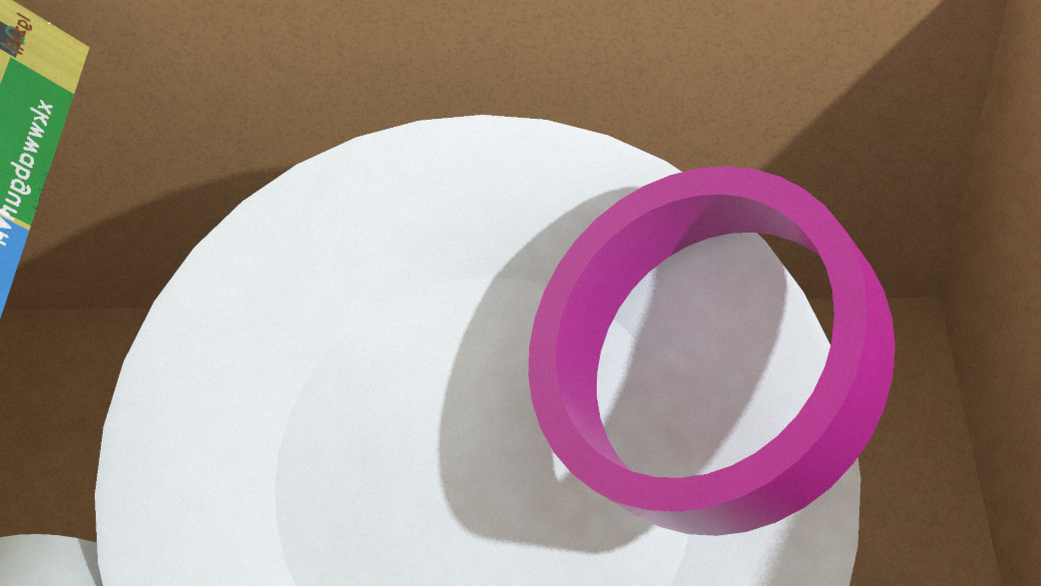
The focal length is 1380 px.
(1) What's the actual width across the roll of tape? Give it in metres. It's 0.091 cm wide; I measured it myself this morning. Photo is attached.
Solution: Roughly 0.091 meters. The 0.091 cm figure must have the wrong number or unit.
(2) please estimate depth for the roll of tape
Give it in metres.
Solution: 0.381 meters
